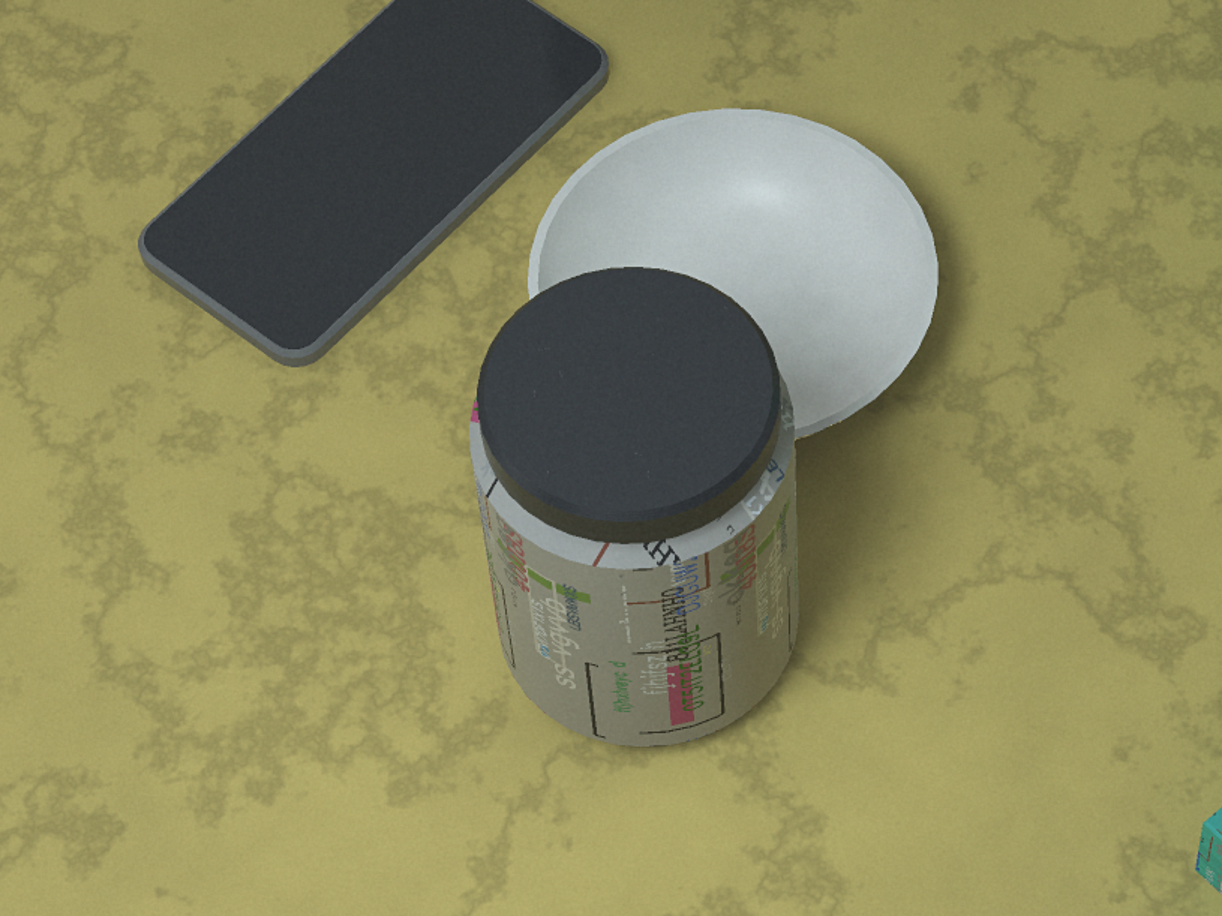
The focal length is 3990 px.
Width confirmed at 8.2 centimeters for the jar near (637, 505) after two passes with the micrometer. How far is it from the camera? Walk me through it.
Physical size: about 8.2 cm (as stated)
Edges: (481, 512), (795, 501)
Apparent size = sqrt((795 - 481)^2 + (512 - 501)^2) = 314 px
Distance = focal length * physical size / apparent size = 3990 * 8.2 / 314 = 104.2 cm
